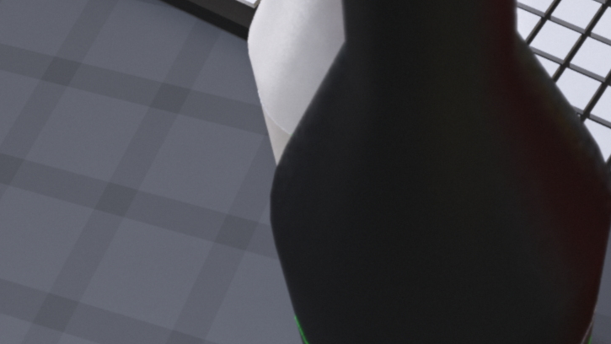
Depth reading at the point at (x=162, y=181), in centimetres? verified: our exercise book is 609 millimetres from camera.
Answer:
Approximately 50.3 cm
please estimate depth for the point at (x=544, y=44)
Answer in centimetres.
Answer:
Approximately 49.8 cm
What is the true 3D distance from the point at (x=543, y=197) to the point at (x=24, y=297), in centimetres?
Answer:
Approximately 29.9 cm
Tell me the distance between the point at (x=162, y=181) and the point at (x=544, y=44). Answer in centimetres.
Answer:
Approximately 17.1 cm
